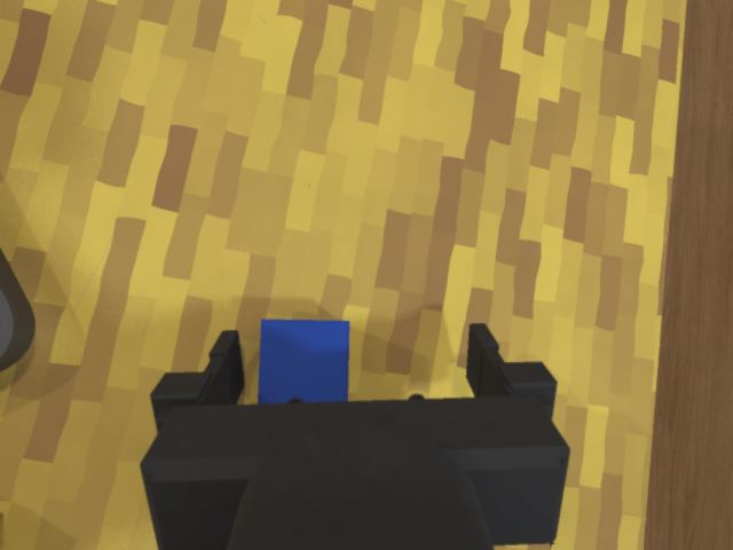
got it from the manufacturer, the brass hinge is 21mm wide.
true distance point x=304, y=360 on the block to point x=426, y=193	95mm
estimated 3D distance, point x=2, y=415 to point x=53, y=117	114mm
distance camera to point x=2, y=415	168mm
